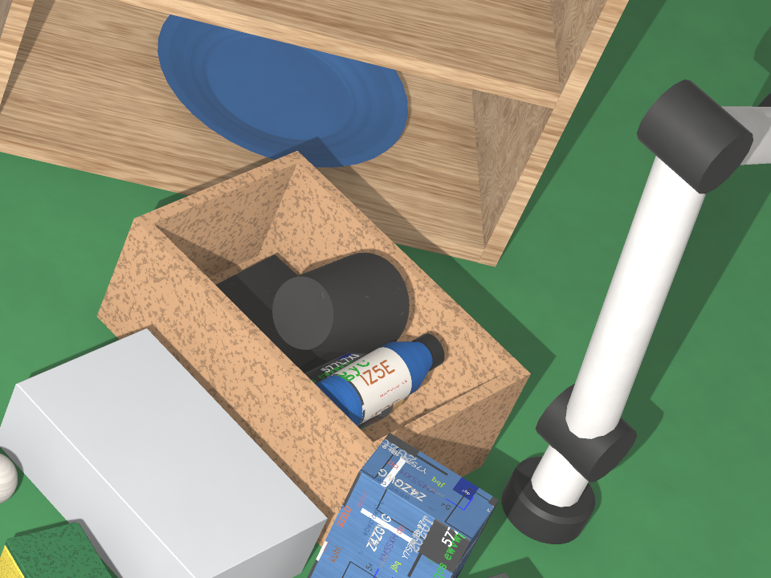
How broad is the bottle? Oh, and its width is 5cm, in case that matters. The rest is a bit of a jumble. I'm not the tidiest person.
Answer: 5cm.
